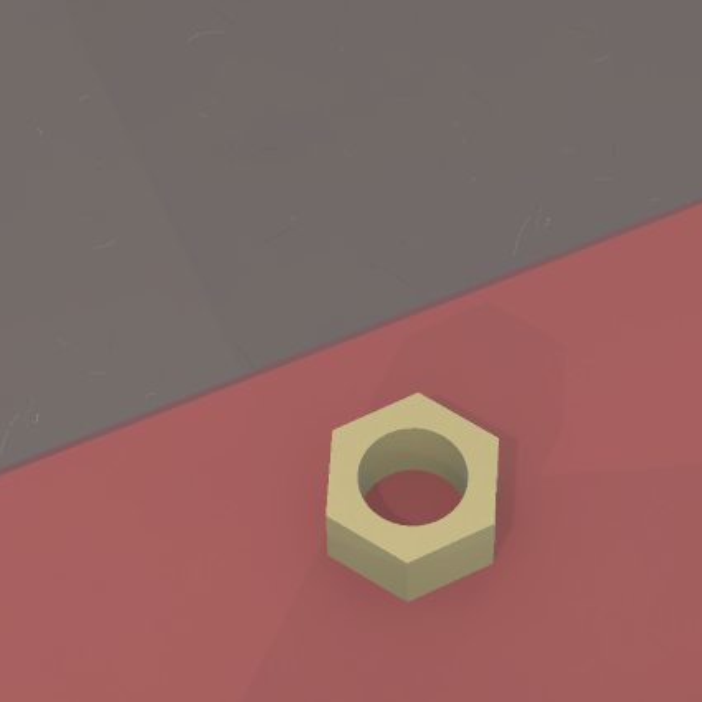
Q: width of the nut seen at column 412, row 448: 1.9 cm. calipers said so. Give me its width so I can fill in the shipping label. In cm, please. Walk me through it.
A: Real size ≈ 1.9 cm (your figure)
So the width is 1.9 cm.
